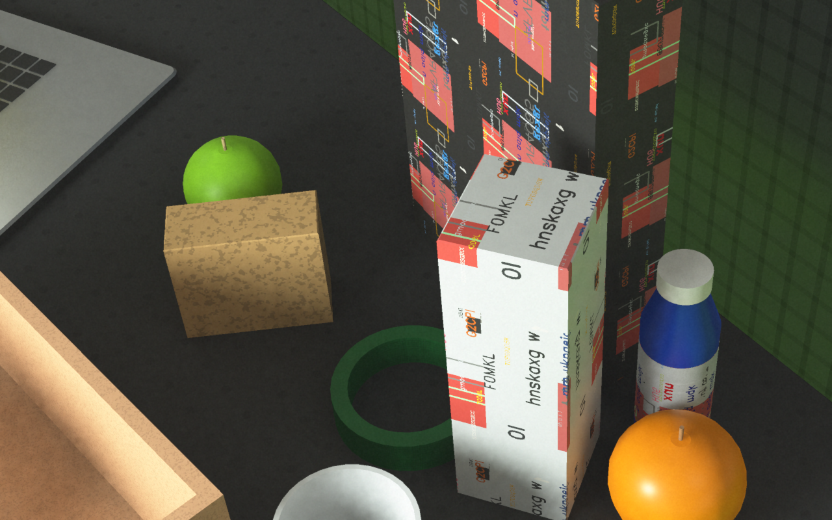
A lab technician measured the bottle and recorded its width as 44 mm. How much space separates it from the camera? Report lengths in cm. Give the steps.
Physical size: about 4.4 cm (as stated)
Endpoints: (639, 334), (719, 340)
Apparent size = sqrt((719 - 639)^2 + (340 - 334)^2) = 80 px
Focal length: about 1400 px
Depth = focal length * physical size / apparent size = 1400 * 4.4 / 80 = 77.0 cm
